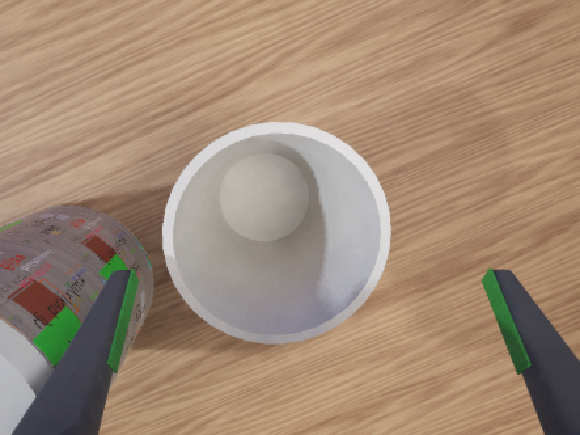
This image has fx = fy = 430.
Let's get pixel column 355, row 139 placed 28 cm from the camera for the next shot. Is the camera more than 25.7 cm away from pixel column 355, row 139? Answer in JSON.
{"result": false}
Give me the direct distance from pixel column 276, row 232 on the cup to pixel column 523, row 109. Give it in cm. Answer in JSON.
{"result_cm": 12.9}
